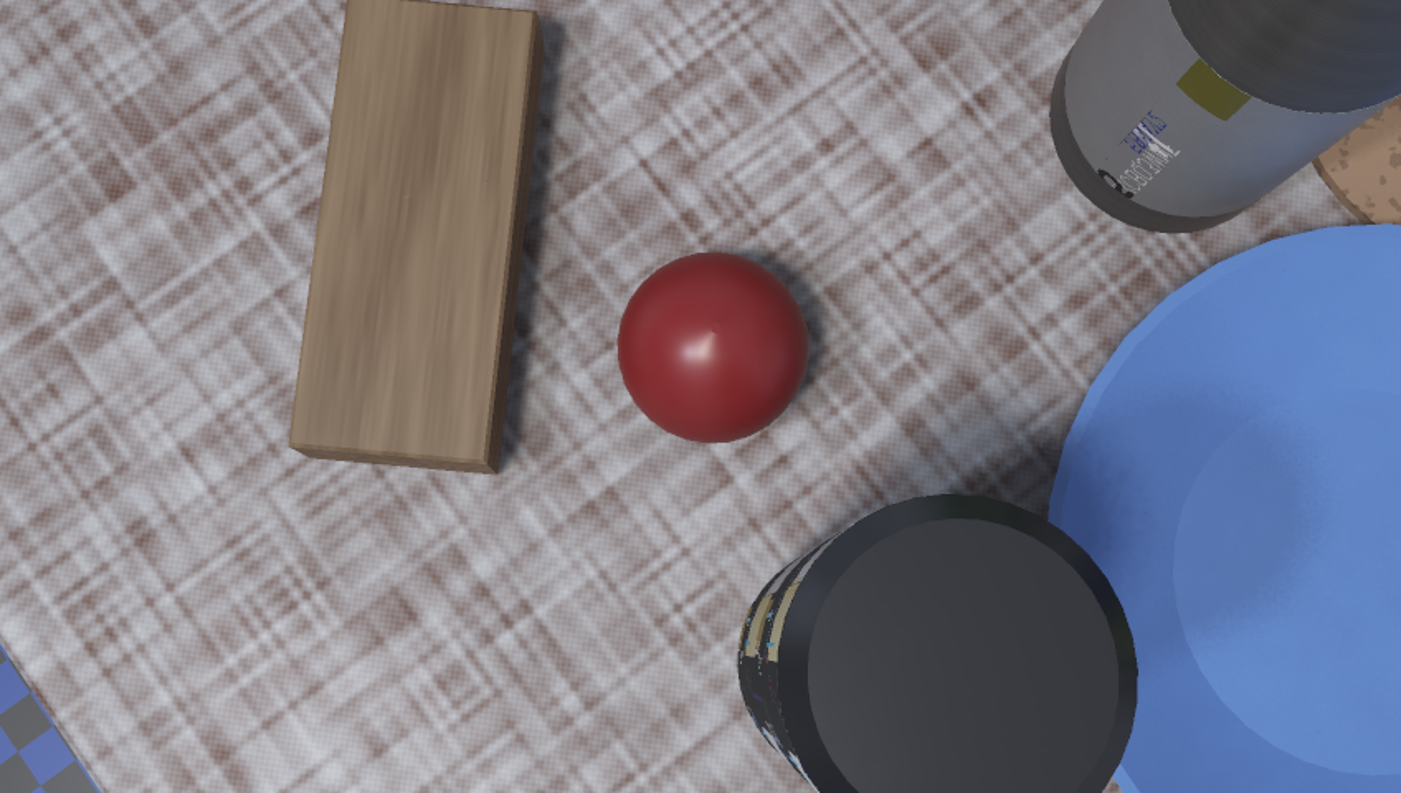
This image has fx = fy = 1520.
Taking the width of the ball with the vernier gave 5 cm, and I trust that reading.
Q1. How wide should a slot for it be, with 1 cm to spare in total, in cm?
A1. 6

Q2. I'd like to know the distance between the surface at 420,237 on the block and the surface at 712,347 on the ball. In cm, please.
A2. 8.9

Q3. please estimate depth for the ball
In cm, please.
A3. 38.6

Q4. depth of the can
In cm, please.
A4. 26.5

